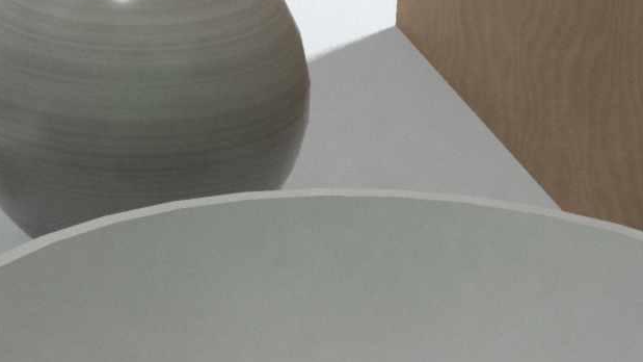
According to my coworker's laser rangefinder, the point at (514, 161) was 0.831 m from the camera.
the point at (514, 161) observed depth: 0.831 m
